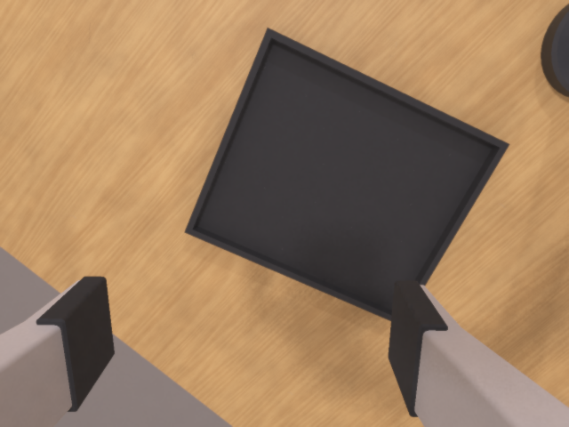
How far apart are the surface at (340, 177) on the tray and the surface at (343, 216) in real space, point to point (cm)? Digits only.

4

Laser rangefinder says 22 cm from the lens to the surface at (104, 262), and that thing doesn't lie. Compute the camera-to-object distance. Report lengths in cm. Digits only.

22

